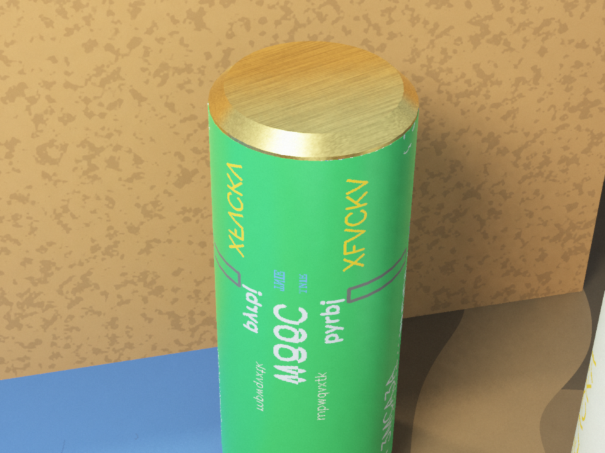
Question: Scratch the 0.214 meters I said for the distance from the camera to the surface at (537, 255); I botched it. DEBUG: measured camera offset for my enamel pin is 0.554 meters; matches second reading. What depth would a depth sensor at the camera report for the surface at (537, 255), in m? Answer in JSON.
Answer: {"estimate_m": 0.44}

